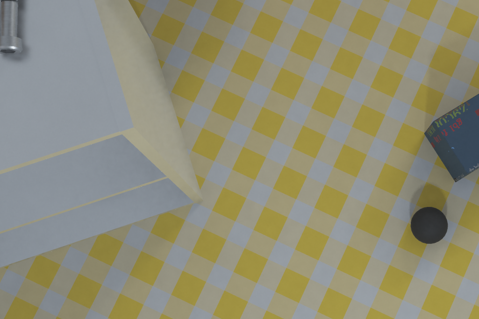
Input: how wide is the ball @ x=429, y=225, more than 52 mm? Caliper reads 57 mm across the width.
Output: yes
